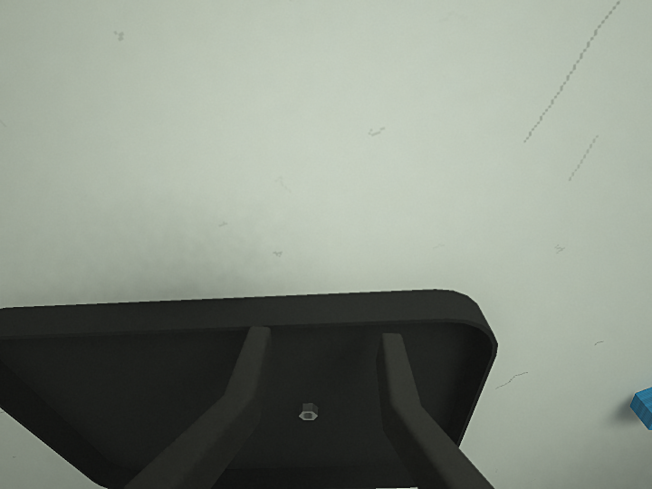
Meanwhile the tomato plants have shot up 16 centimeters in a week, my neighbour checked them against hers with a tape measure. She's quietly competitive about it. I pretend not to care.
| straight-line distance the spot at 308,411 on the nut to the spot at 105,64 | 18 centimeters |
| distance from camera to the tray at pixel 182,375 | 17 centimeters |
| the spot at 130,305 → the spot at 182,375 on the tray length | 5 centimeters |
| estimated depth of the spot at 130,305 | 14 centimeters |
